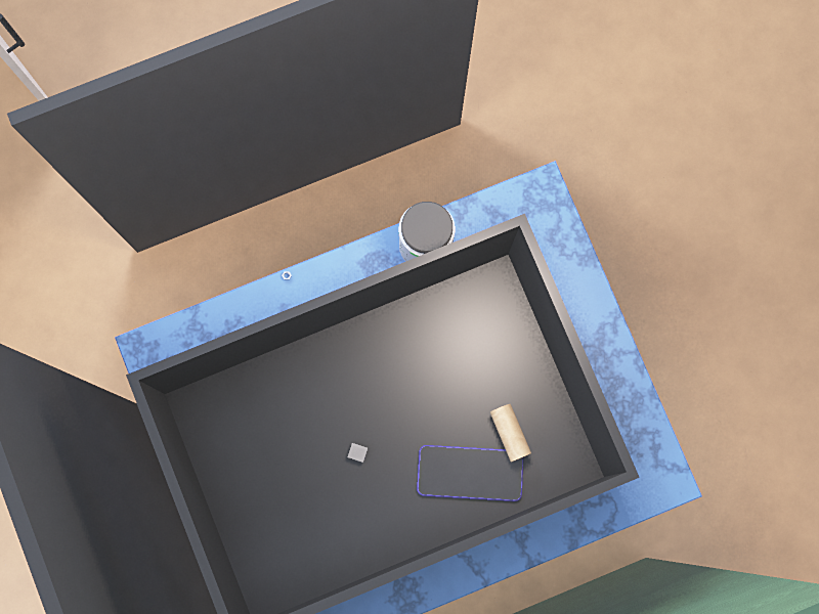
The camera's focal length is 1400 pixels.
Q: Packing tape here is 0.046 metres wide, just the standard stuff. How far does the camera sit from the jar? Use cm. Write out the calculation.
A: True span ≈ 8.1 cm
Endpoints: (399, 237), (451, 216)
Span in pixels = √((451 - 399)² + (237 - 216)²) = 56 px
Depth = focal length · true span / span in pixels = 1400 · 8.1 / 56 = 202.5 cm
